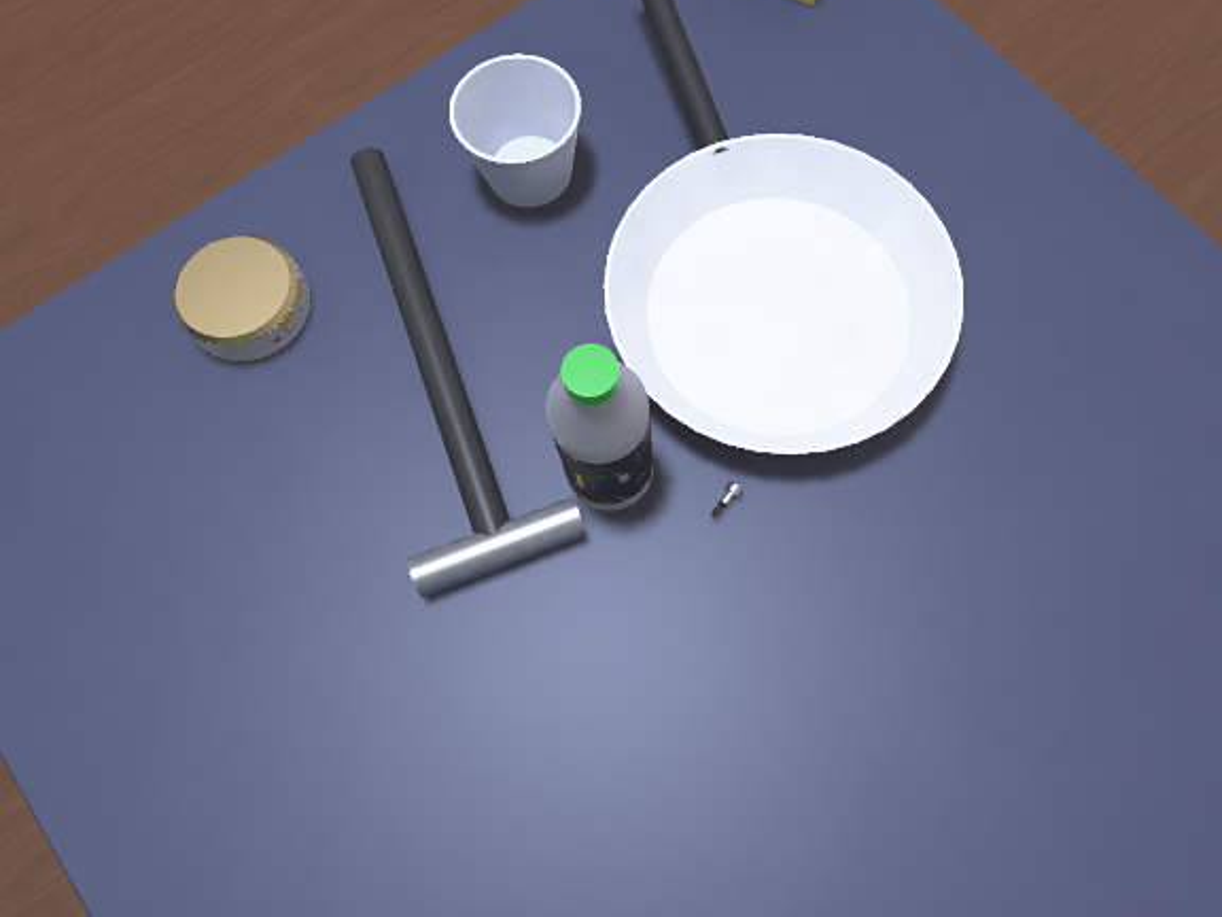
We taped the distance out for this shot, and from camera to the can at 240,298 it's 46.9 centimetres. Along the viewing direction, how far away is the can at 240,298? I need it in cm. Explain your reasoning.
Distance from the camera = 46.9 cm, as given
So the depth is 46.9 cm.
